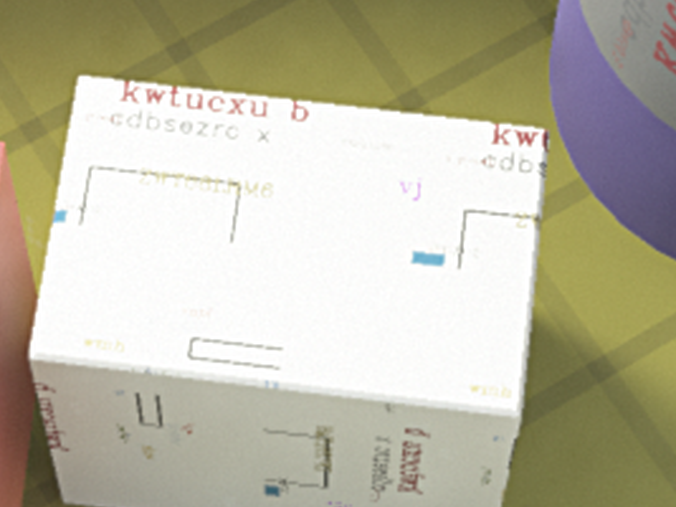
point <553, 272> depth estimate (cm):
43.3
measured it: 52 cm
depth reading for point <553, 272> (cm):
52
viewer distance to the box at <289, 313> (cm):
43.5
